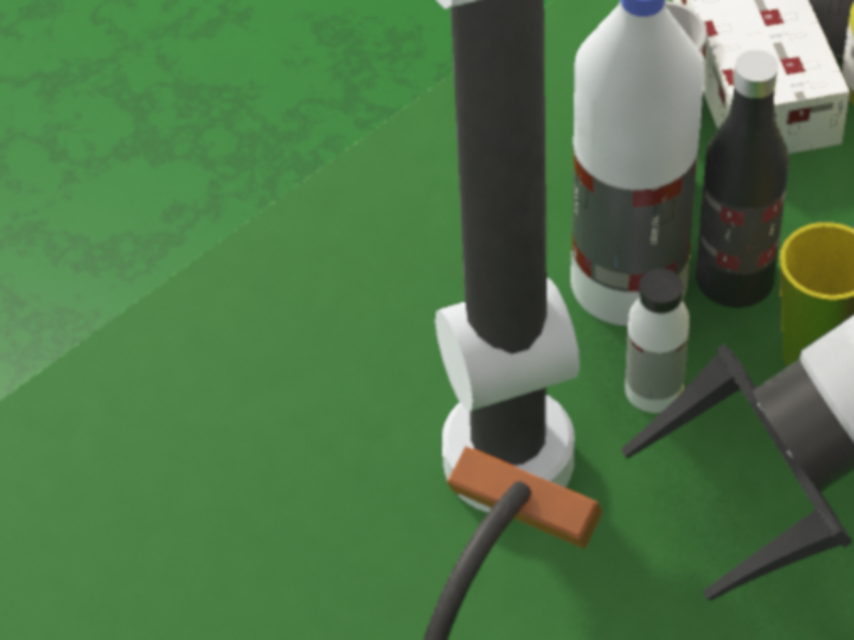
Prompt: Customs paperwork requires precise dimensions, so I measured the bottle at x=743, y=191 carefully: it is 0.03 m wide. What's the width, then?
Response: 0.03 m.

